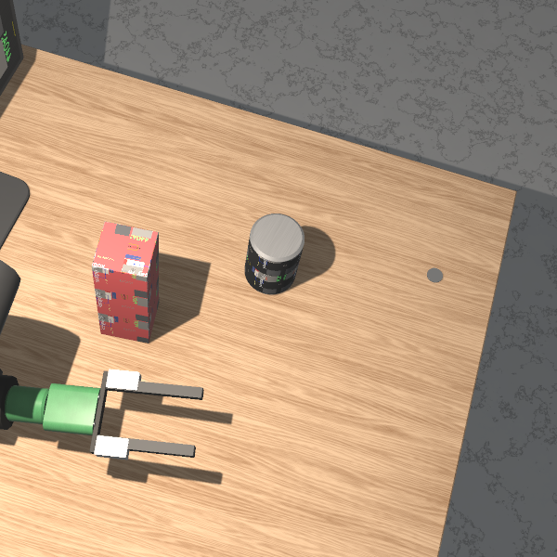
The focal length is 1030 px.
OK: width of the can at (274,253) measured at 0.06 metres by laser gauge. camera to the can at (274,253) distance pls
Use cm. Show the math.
Real span = 6.0 cm (as stated)
Endpoints: (248, 247), (298, 260)
Apparent span = sqrt((298 - 248)**2 + (260 - 247)**2) = 52 px
Distance from the camera = focal length * real span / apparent span = 1030 * 6.0 / 52 = 118.8 cm
